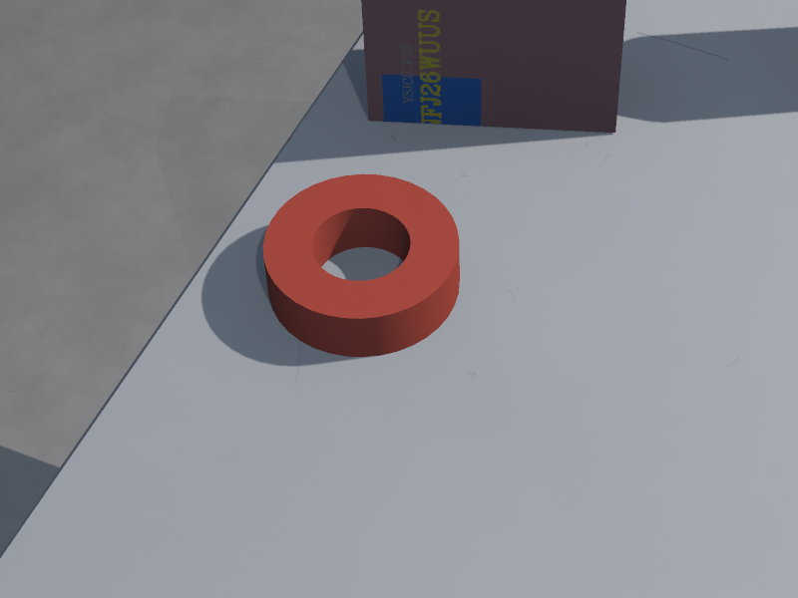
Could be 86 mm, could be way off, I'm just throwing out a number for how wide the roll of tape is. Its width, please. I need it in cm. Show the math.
Depth ≈ 56.8 cm
Endpoints: (264, 265), (459, 265)
Size in the image = 459 − 264 = 195 px
Focal length ≈ 1780 px
Physical size = depth × size in the image ÷ focal length = 56.8 × 195 ÷ 1780 = 6.2 cm
